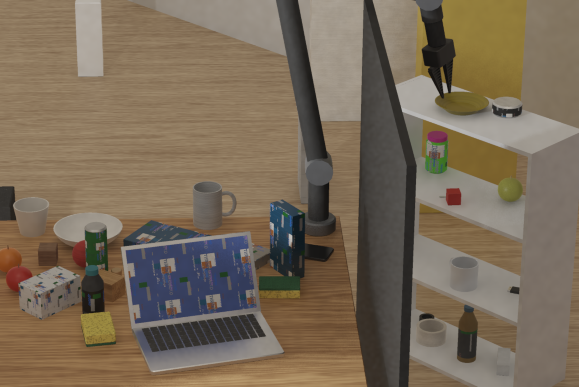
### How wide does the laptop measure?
30cm

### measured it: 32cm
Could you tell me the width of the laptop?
32cm

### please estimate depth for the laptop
457cm

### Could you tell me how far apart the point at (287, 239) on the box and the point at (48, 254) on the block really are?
62cm

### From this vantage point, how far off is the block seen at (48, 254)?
484cm

